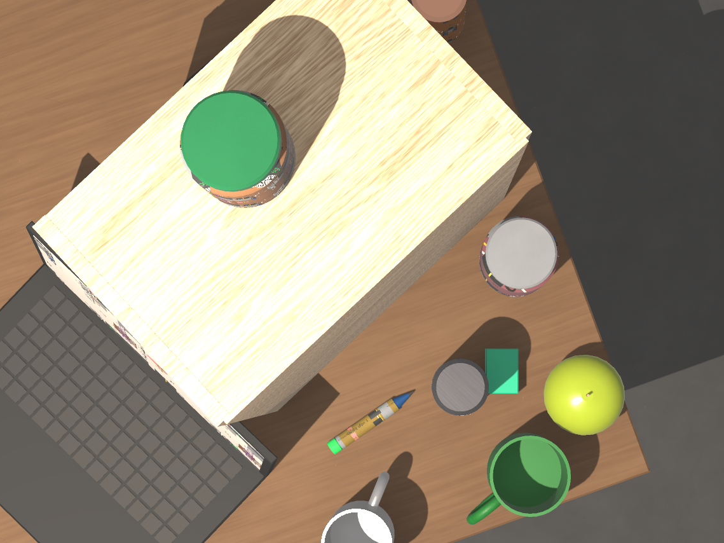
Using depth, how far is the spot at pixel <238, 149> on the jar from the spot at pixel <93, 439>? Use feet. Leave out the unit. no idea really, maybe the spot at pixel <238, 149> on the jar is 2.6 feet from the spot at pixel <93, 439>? 2.1
